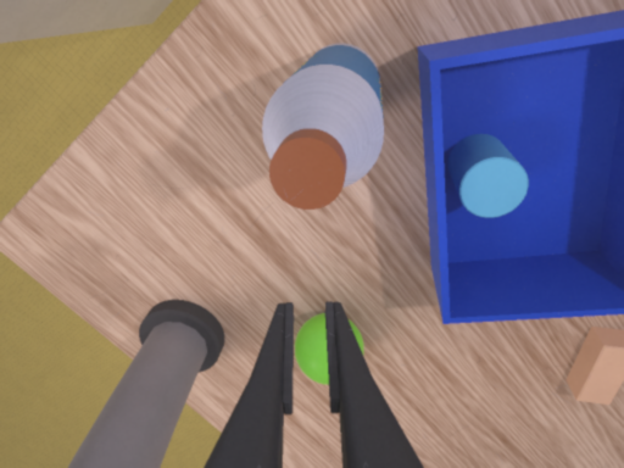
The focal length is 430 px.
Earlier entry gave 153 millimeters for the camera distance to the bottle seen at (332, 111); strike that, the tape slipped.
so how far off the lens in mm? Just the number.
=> 187
